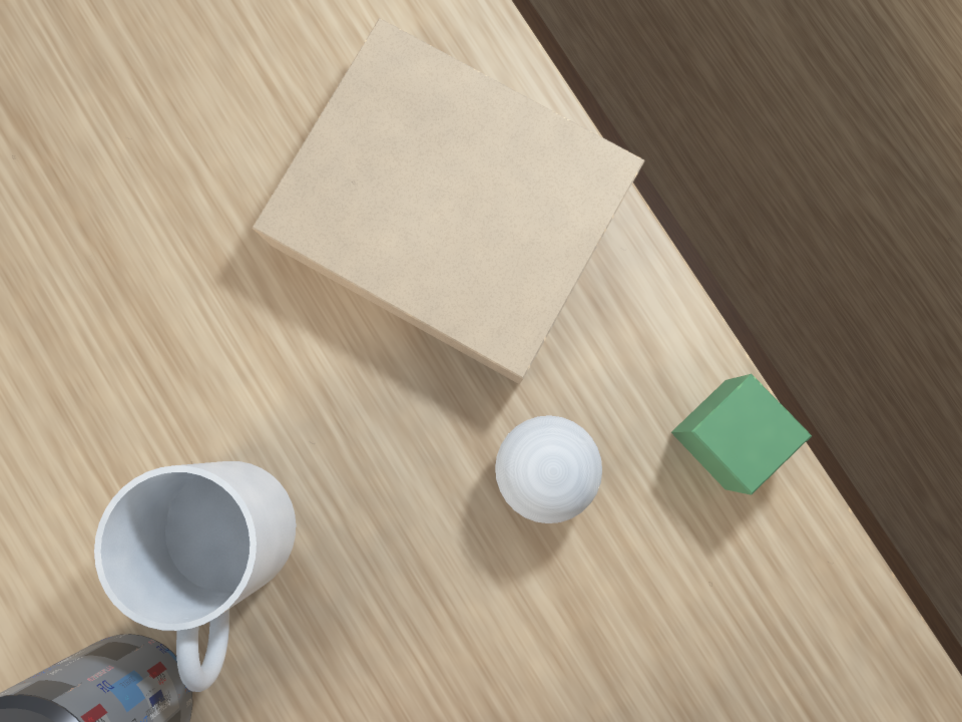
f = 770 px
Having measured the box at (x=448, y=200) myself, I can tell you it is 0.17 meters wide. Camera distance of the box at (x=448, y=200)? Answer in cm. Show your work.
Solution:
Real size = 17.0 cm (your figure)
Edges: (314, 123), (582, 272)
Size in the image = √((582 − 314)² + (272 − 123)²) = 307 px
Distance from the camera = focal length × real size ÷ size in the image = 770 × 17.0 ÷ 307 = 42.6 cm
